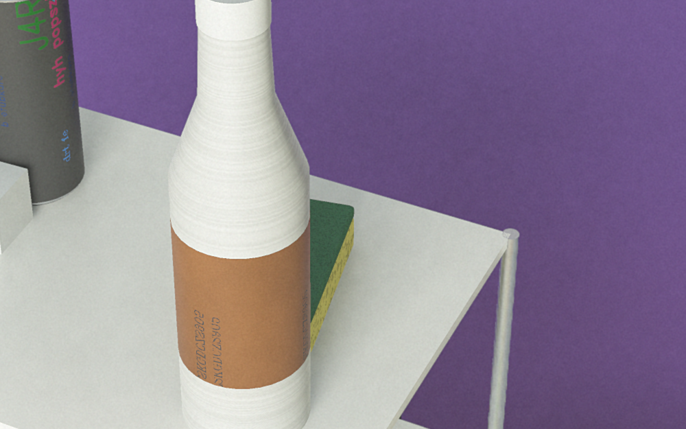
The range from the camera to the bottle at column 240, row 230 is 78.6 cm.
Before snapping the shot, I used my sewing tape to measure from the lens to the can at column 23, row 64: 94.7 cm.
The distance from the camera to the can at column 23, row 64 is 94.7 cm.
